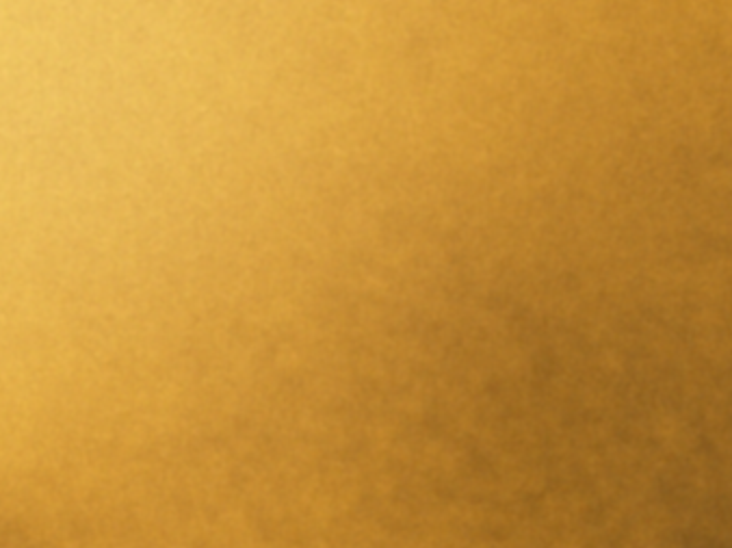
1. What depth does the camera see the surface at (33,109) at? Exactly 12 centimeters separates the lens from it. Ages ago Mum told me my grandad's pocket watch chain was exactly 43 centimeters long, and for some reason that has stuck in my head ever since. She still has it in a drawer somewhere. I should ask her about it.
It's 12 centimeters, as stated.
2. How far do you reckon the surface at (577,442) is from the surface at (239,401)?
Straight line: 4.1 centimeters.
